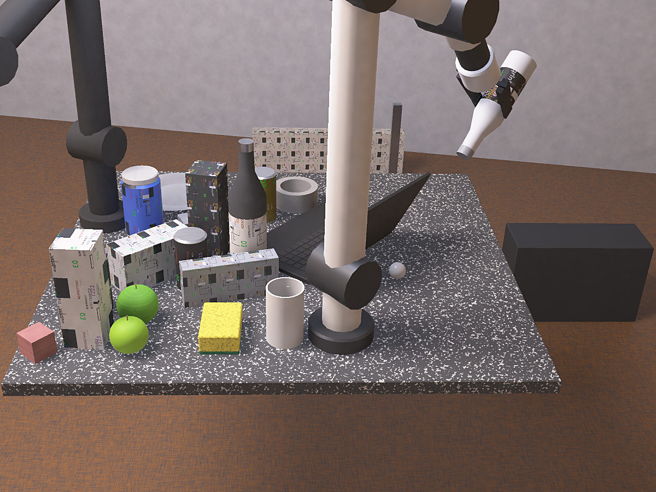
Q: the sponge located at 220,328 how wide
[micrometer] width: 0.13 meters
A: 0.13 meters
